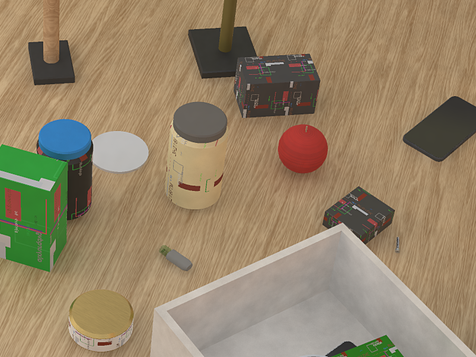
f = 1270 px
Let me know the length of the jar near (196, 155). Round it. 16 cm
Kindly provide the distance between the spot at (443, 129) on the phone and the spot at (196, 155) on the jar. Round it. 47 cm
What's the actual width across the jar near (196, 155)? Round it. 8 cm
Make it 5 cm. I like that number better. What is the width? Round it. 8 cm
